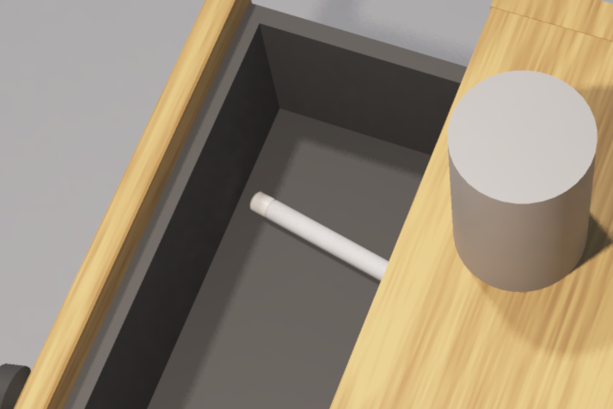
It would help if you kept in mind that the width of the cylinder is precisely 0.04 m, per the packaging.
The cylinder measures 0.04 m across.
